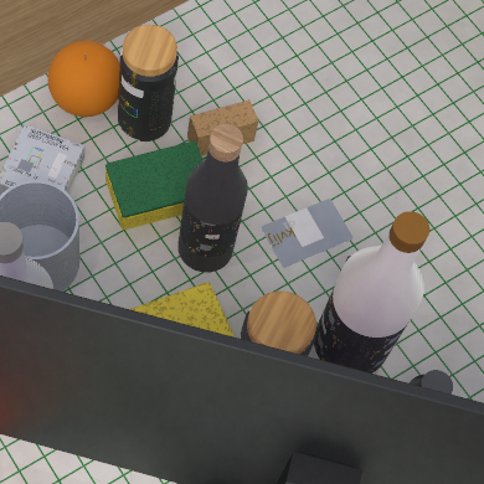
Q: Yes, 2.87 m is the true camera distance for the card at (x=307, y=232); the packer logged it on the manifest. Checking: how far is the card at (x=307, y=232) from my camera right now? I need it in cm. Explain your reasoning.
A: Distance from the camera ~ 287.0 cm (from the question)
Answer: 287.0 cm
